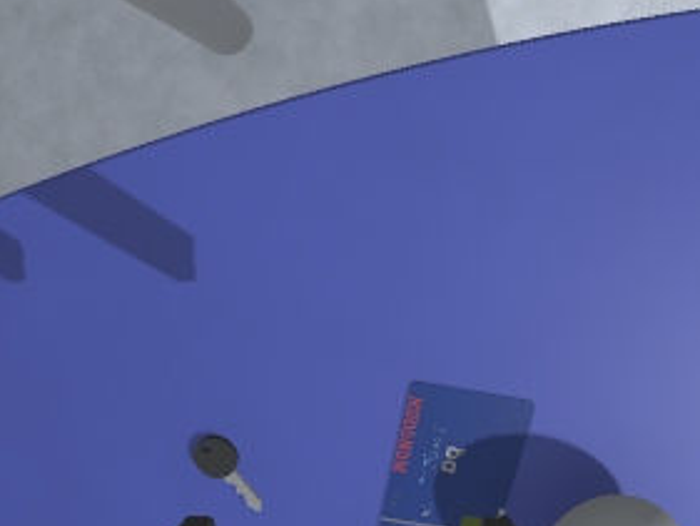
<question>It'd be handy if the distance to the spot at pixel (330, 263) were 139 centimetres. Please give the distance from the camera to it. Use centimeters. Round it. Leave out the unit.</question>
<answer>26</answer>
